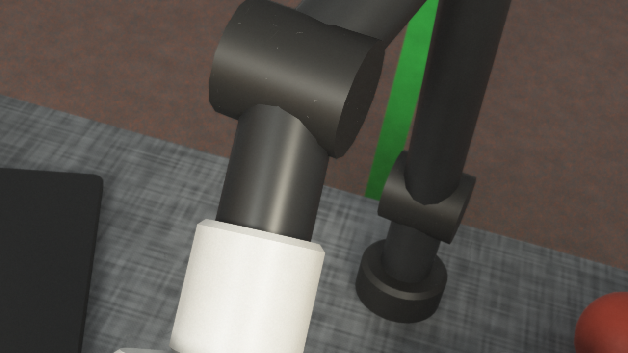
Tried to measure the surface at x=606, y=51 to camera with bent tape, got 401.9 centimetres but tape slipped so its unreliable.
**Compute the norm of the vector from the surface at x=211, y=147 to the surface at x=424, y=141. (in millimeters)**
1831

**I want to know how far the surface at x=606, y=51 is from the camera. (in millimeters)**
3244

